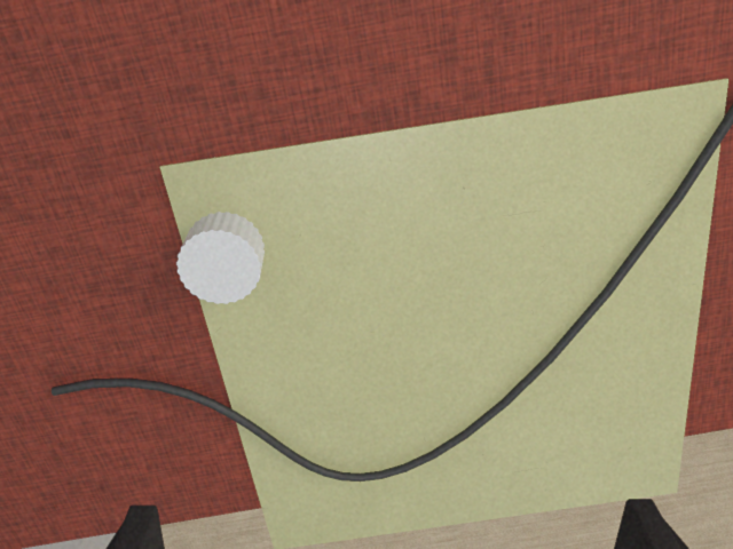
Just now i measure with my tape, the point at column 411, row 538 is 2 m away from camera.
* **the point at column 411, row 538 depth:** 2 m
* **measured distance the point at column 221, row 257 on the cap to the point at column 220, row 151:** 0.07 m
